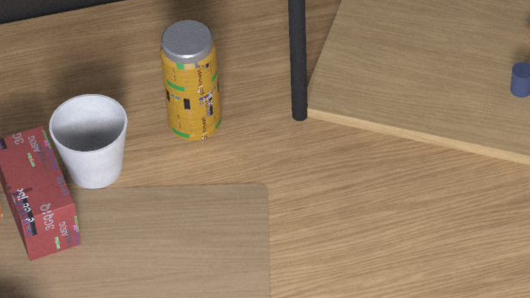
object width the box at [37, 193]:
0.2 feet
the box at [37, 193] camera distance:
6.6 feet
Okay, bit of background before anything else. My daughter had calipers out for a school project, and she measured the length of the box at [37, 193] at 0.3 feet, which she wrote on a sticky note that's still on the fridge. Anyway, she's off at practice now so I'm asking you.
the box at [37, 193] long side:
0.3 feet
